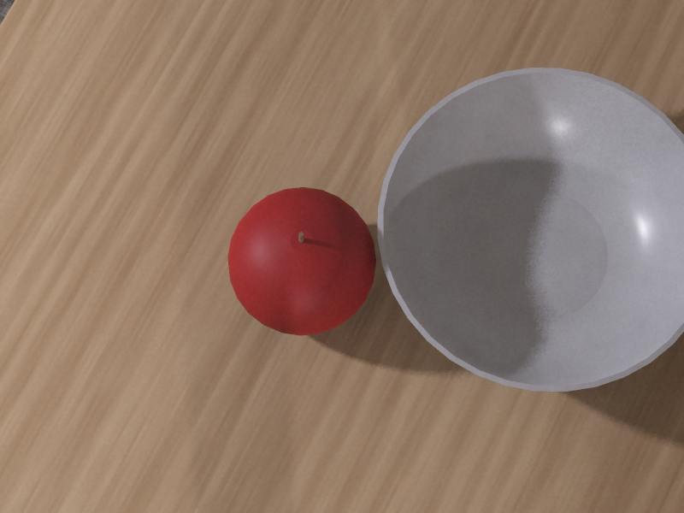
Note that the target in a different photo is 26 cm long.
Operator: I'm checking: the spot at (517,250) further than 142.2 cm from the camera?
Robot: no
